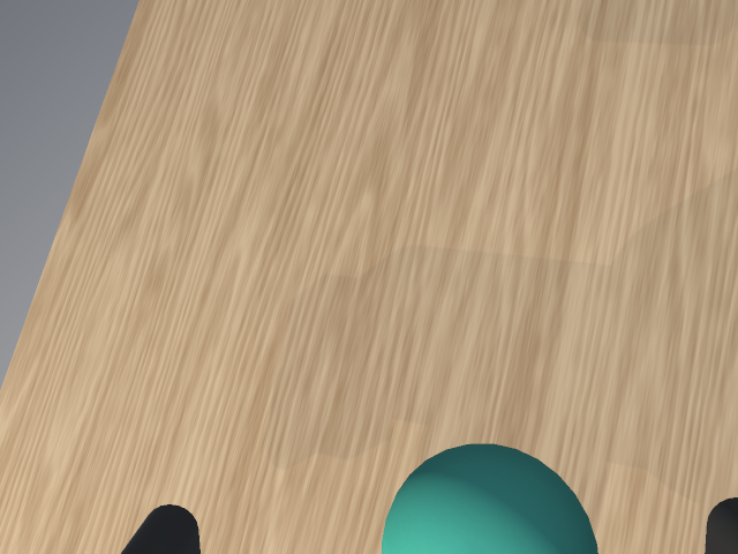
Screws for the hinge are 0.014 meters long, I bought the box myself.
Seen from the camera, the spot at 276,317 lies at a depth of 0.16 meters.
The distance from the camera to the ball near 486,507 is 0.096 meters.
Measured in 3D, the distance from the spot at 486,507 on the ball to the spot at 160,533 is 0.055 meters.
